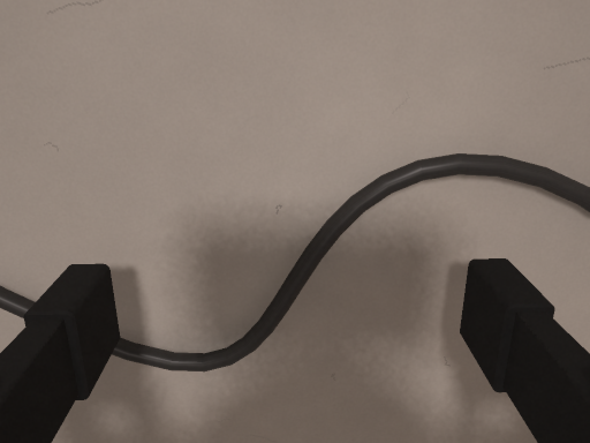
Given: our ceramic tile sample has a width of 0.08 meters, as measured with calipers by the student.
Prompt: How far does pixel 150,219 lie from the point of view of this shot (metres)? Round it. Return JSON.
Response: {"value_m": 0.14}

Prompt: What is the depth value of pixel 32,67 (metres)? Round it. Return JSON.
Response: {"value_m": 0.12}

